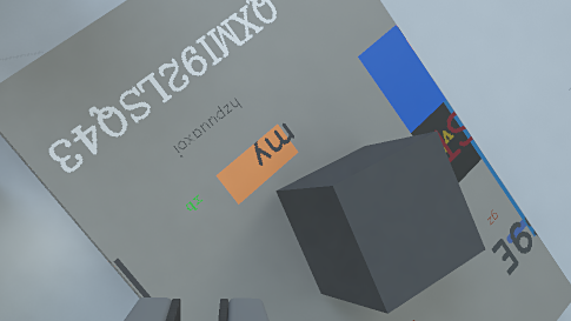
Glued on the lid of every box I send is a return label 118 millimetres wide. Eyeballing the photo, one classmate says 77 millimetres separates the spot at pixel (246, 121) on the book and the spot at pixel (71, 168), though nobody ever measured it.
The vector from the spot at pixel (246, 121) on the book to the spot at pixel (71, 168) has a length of 63 millimetres.
